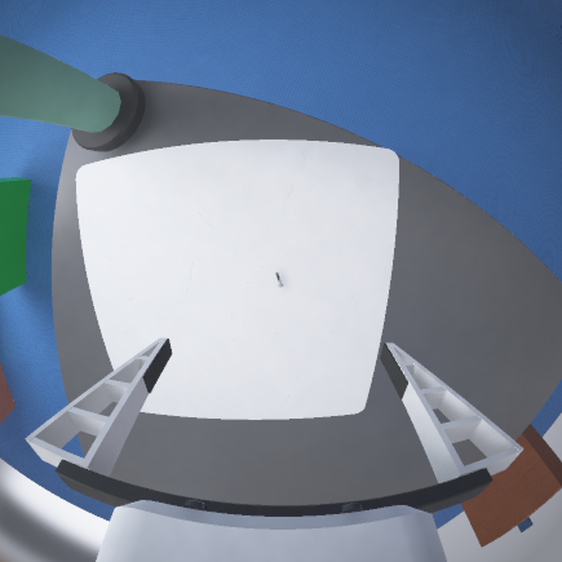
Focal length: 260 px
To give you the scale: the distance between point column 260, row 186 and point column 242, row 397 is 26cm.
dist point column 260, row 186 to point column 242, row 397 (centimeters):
26
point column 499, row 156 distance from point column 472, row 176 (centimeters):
25
